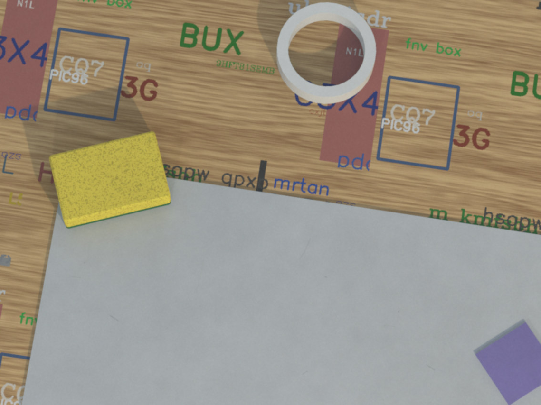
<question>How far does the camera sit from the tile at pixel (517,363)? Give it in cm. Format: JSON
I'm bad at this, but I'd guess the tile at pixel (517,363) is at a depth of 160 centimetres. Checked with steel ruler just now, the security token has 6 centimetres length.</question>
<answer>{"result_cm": 213}</answer>
